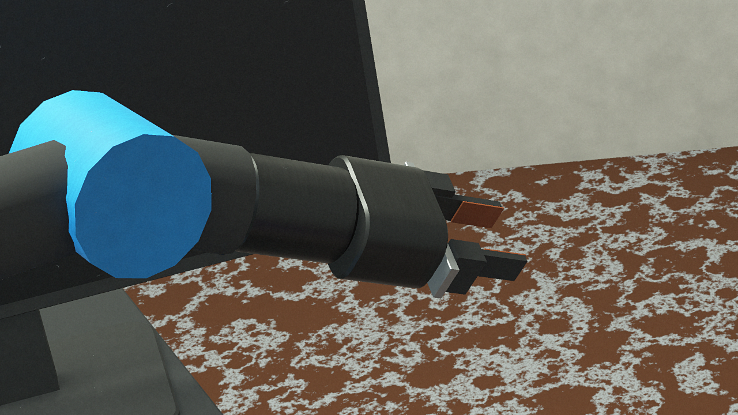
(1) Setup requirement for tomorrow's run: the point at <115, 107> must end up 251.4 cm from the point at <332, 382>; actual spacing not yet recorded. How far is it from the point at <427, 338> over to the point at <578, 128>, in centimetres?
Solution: Approximately 65.9 cm
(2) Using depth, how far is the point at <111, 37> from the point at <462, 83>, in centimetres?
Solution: Approximately 216 cm
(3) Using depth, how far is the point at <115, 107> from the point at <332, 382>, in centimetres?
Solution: Approximately 197.9 cm
